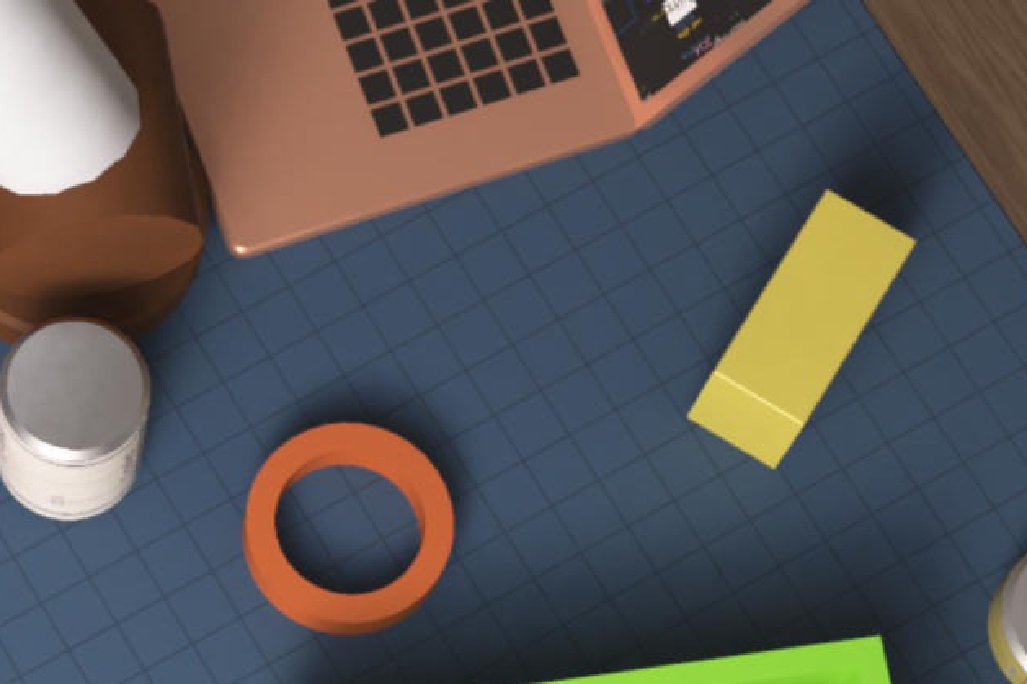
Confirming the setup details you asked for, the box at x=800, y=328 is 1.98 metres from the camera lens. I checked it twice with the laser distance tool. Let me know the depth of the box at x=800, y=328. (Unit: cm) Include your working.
Depth ≈ 198.0 cm, as given
So the depth is 198.0 cm.
